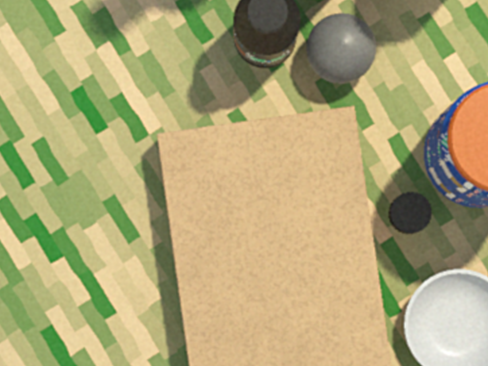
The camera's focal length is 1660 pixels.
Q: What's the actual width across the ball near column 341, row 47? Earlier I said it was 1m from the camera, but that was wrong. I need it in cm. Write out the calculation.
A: Distance ≈ 132.8 cm
Opposite edges: (306, 48), (375, 48)
Span in pixels = 375 − 306 = 69 px
Real span = distance × span in pixels / focal length = 132.8 × 69 / 1660 = 5.5 cm
